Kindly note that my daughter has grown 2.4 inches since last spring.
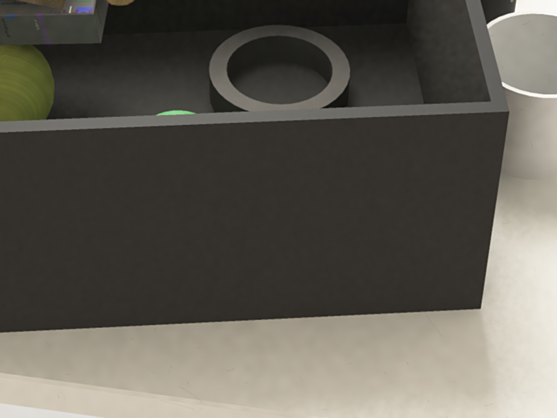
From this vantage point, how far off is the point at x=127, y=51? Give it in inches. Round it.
54
